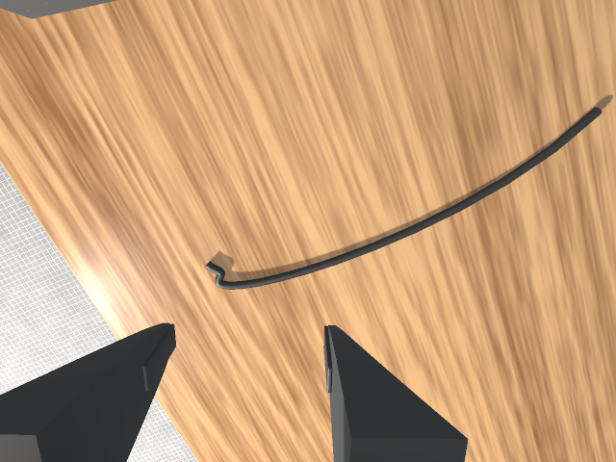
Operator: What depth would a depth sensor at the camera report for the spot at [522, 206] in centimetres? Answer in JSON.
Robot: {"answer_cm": 23.8}
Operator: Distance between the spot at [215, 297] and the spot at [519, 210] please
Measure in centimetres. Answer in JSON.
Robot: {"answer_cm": 20.8}
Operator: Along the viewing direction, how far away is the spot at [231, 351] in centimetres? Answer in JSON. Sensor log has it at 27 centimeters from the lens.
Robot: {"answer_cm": 27}
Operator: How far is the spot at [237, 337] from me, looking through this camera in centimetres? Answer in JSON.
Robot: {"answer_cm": 26.6}
